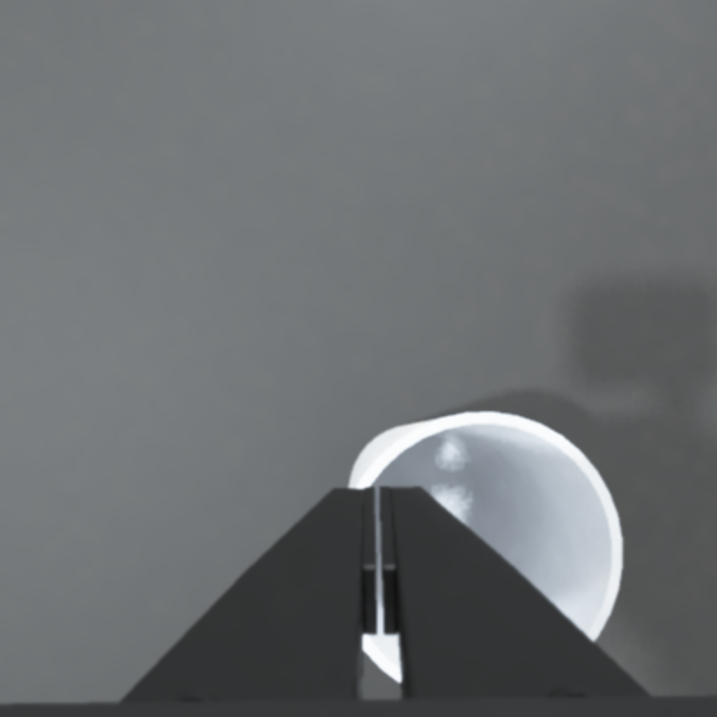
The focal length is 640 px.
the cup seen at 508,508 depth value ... 0.257 metres
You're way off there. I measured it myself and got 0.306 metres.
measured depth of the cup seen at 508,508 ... 0.306 metres
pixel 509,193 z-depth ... 0.358 metres
